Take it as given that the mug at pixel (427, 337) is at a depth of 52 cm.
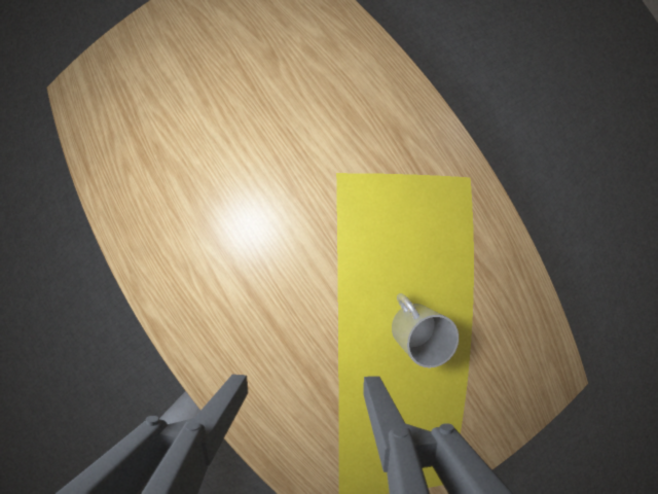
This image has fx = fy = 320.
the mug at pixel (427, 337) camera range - 52 cm
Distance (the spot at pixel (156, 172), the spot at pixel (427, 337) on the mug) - 57 cm
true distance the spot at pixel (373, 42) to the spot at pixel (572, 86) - 177 cm
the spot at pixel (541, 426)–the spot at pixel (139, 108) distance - 111 cm
